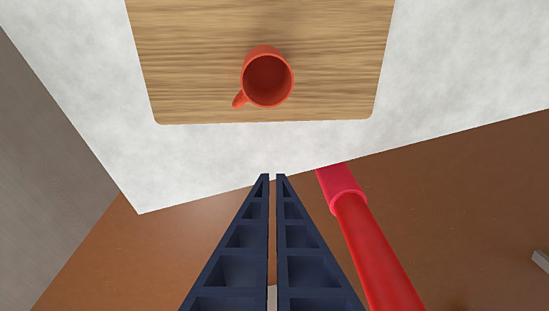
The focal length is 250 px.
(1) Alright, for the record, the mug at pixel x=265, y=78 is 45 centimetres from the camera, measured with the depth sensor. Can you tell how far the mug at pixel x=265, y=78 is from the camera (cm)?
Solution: 45
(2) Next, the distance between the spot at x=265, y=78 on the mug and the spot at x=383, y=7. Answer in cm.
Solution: 22.5
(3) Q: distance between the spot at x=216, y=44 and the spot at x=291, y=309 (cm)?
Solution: 42.8
